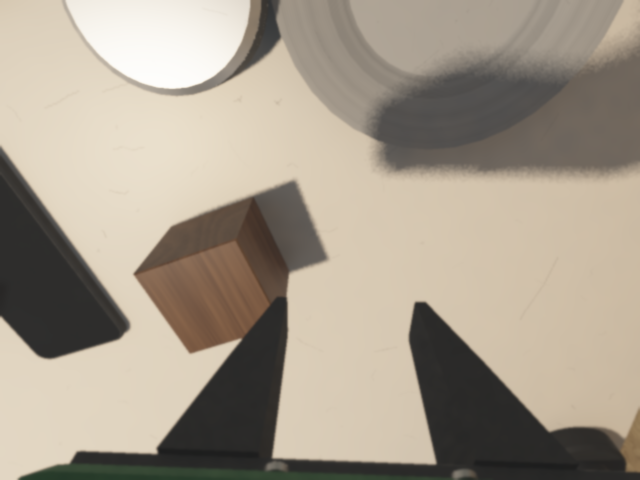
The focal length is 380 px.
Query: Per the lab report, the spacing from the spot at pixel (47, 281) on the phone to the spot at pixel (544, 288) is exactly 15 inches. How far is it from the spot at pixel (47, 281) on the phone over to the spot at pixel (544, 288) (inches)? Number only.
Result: 15
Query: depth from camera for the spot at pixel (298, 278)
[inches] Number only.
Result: 11.5
